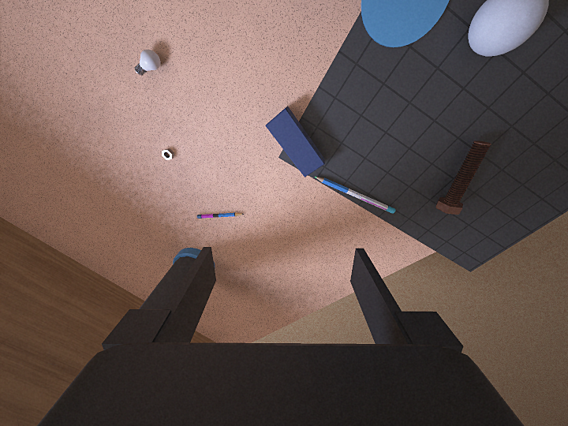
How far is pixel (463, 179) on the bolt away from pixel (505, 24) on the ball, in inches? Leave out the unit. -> 7
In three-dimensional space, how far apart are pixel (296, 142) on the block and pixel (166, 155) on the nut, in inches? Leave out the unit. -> 9
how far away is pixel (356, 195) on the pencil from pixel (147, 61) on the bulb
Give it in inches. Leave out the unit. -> 14
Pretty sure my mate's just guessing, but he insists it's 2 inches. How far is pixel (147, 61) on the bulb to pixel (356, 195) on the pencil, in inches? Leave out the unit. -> 14
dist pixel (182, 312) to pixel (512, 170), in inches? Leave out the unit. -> 18
